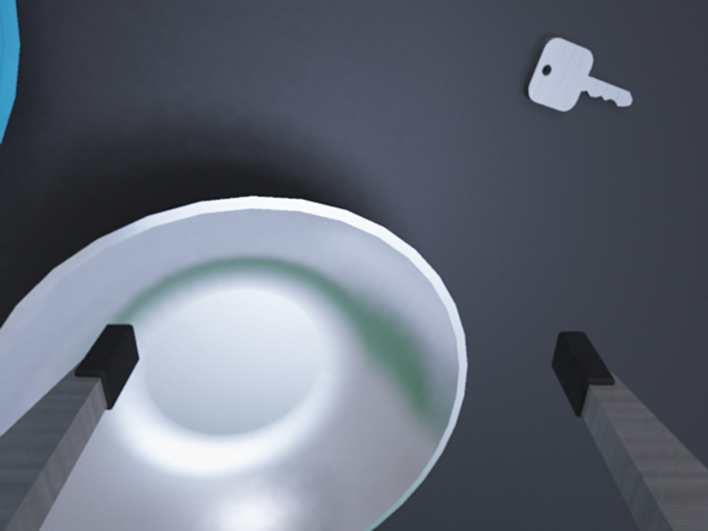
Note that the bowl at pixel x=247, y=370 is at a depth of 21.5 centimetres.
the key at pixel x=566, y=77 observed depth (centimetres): 20.4
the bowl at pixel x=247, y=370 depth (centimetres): 21.5
